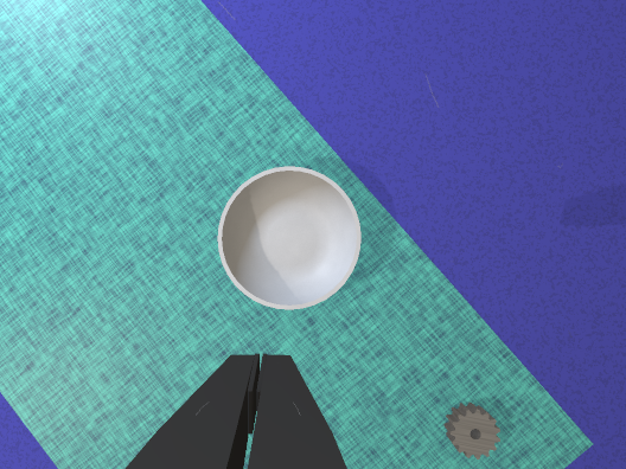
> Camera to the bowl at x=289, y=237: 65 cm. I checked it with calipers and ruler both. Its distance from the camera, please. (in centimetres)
65 cm.
